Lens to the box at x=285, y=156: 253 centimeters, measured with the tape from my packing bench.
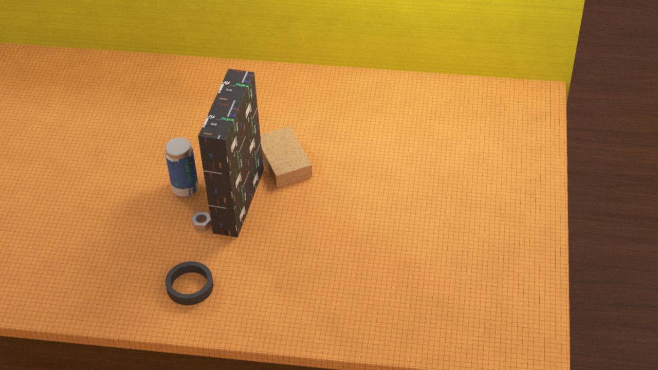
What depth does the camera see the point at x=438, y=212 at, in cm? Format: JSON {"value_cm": 246}
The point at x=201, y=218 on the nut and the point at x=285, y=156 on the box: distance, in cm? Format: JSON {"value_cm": 24}
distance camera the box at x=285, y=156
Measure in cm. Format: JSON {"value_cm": 253}
